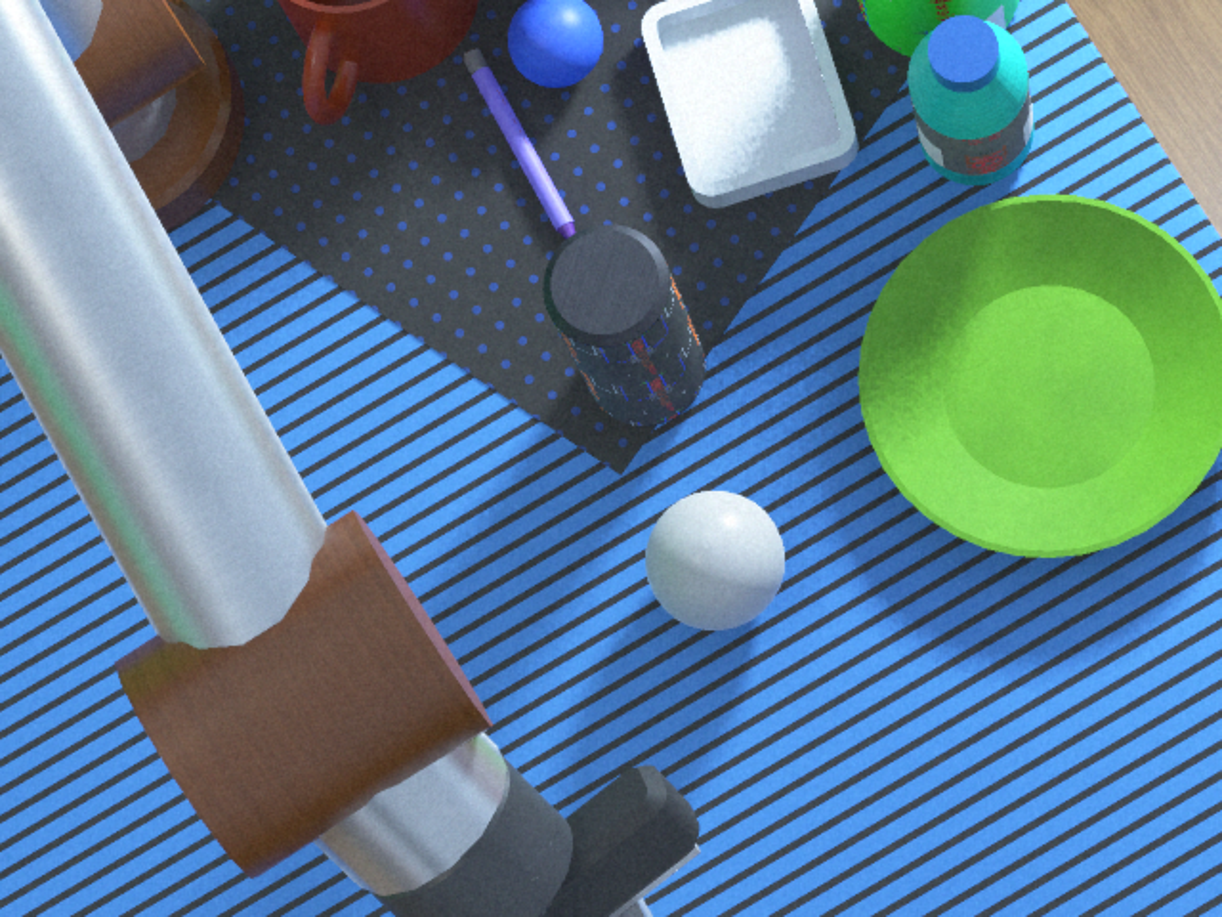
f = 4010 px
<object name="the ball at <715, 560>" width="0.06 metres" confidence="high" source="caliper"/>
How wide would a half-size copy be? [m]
0.03
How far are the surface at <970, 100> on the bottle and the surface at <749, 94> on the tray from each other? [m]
0.14
